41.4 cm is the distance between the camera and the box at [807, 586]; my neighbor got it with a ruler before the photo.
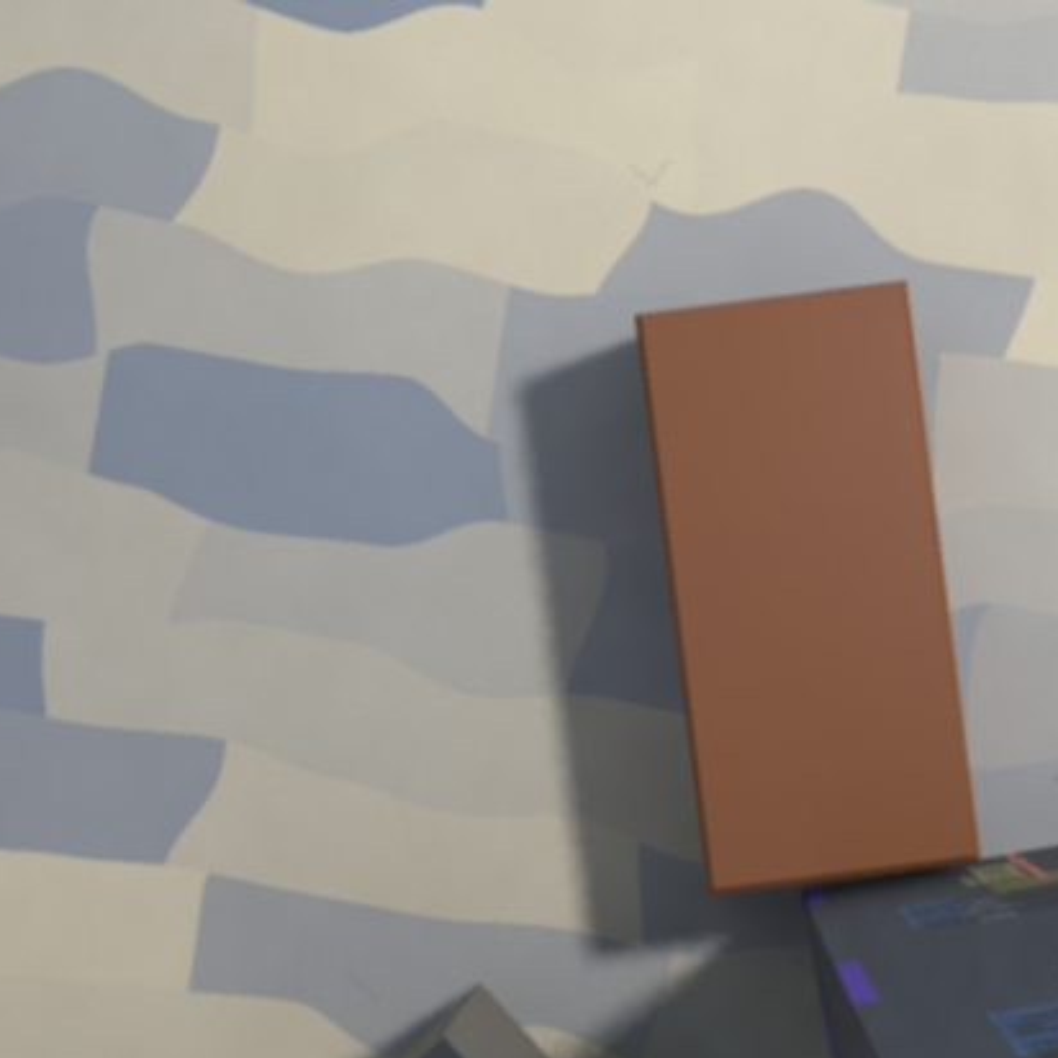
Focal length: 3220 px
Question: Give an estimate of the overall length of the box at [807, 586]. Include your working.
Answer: Distance from the camera ≈ 41.4 cm (from the question)
Edge pixels: (770, 299), (844, 877)
Span in pixels = √((844 − 770)² + (877 − 299)²) = 583 px
True span = distance from the camera × span in pixels / focal length = 41.4 × 583 / 3220 = 7.5 cm
